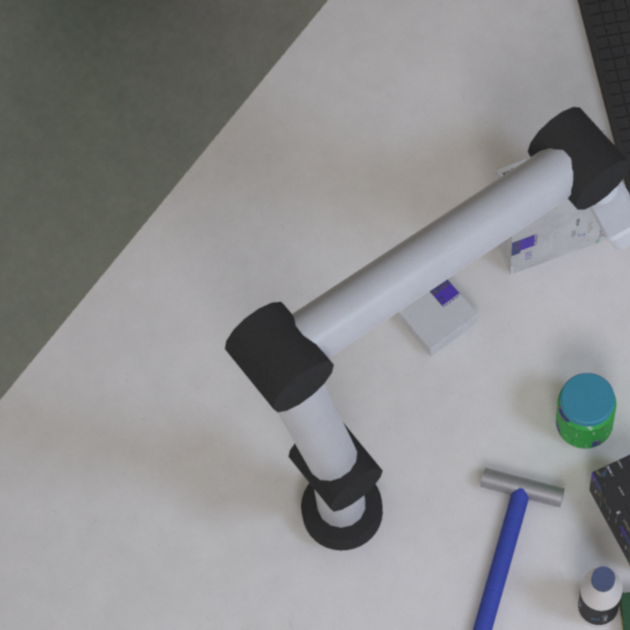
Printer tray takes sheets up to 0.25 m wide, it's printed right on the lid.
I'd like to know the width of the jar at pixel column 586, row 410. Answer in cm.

8 cm

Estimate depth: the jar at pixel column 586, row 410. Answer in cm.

320 cm

